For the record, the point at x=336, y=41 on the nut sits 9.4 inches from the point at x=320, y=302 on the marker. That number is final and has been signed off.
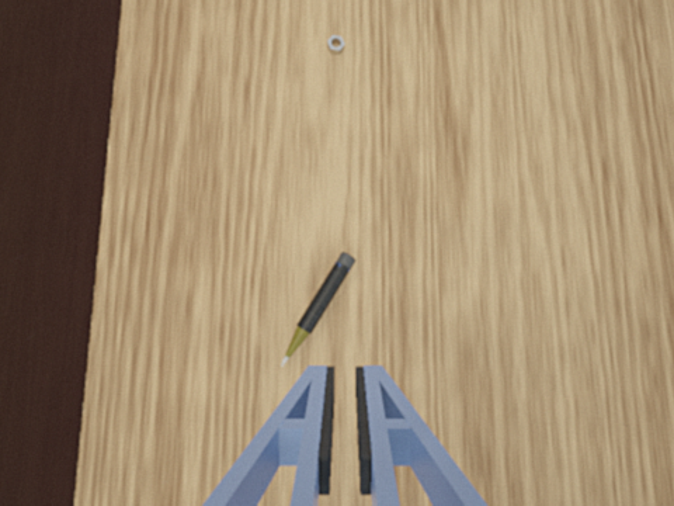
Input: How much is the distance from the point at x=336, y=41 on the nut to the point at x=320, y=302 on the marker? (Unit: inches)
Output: 9.4
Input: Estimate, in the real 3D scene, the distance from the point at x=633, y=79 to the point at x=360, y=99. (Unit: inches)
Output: 10.8
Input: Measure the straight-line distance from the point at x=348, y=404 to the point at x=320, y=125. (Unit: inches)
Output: 9.4
